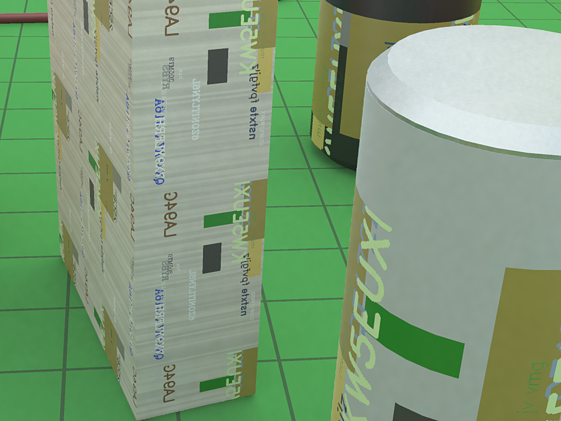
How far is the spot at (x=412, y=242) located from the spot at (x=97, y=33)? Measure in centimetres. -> 11 centimetres.
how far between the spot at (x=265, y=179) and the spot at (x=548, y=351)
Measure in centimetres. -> 9.3 centimetres.
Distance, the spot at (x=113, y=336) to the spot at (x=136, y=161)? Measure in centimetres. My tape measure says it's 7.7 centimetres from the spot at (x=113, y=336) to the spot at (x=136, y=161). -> 7.7 centimetres.
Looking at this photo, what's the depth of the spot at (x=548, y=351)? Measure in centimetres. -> 22.7 centimetres.
